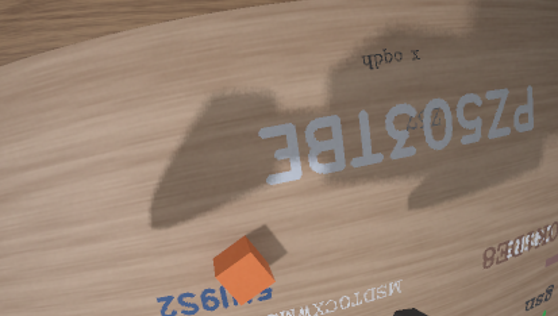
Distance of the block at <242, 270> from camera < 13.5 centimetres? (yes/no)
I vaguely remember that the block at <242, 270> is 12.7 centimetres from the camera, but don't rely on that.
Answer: no
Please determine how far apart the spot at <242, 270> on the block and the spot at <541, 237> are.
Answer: 20 centimetres
